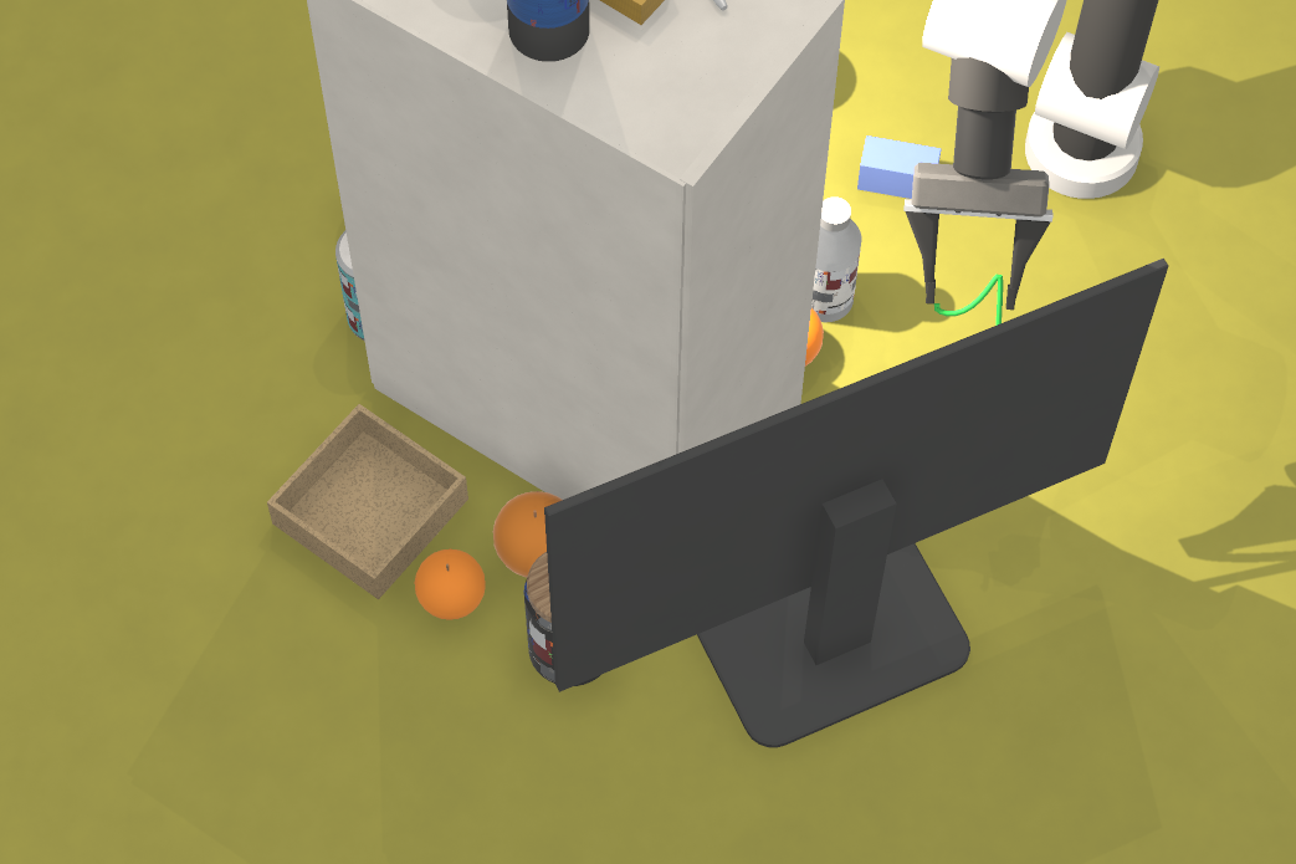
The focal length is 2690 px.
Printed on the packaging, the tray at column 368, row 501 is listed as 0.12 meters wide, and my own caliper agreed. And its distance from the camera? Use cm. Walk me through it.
Real size = 12.0 cm (your figure)
Edge pixels: (314, 452), (423, 549)
Size in pixels = √((423 - 314)² + (549 - 452)²) = 146 px
Distance = focal length · real size / size in pixels = 2690 · 12.0 / 146 = 221.1 cm
